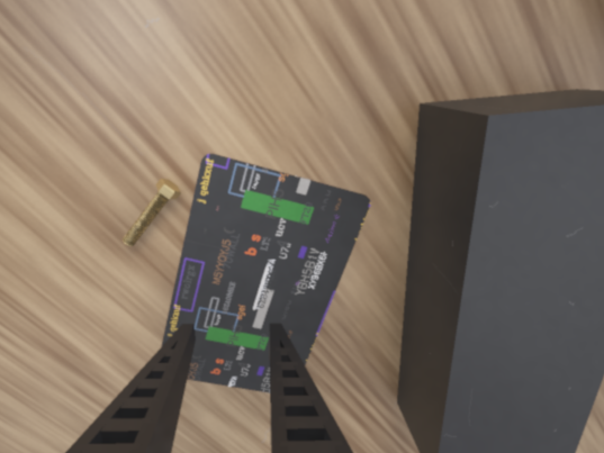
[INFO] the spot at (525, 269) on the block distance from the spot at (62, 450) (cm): 18
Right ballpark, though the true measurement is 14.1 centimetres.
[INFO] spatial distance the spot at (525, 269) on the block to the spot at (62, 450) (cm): 14.1
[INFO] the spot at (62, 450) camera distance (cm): 11.2
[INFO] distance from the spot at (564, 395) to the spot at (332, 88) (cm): 8.8
